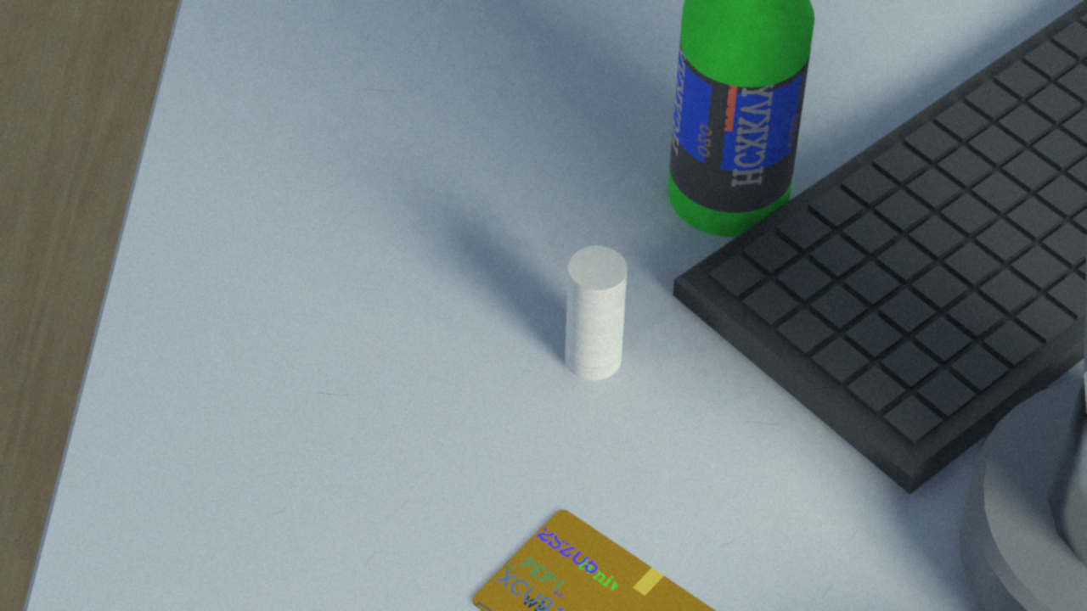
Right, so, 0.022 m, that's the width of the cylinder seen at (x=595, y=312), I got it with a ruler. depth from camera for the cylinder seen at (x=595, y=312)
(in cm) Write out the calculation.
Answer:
Real size = 2.2 cm (given)
Opposite edges: (566, 312), (623, 314)
Size in pixels = √((623 − 566)² + (314 − 312)²) = 57 px
Focal length ≈ 2330 px
Distance = focal length × real size ÷ size in pixels = 2330 × 2.2 ÷ 57 = 89.9 cm
